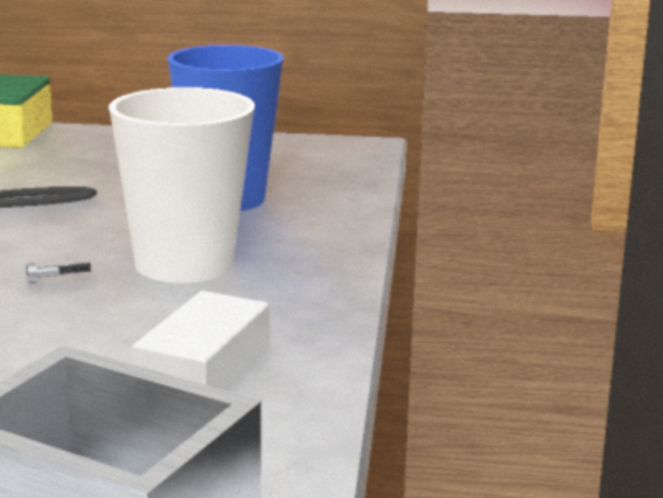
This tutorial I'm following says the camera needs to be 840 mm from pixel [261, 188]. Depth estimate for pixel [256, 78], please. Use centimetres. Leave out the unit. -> 80.5
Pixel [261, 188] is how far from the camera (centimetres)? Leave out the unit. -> 84.9
